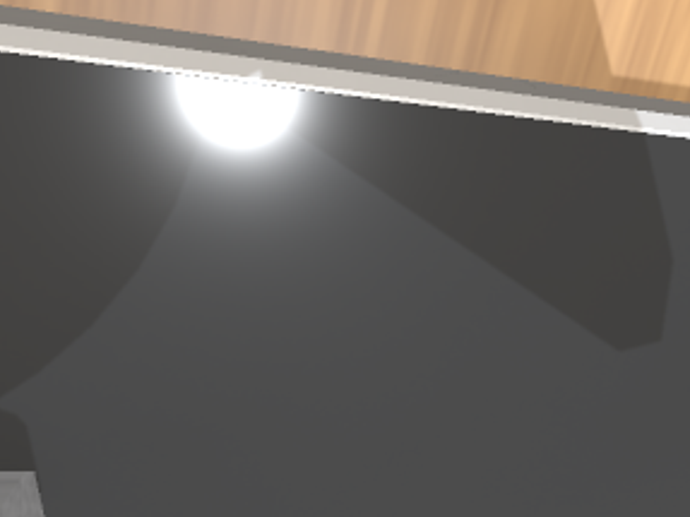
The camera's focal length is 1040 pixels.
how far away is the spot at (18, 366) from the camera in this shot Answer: 11.5 cm
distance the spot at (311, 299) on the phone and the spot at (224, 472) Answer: 2.6 cm
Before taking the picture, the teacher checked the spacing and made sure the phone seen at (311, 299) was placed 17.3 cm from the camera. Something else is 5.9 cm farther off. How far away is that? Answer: 23.2 cm
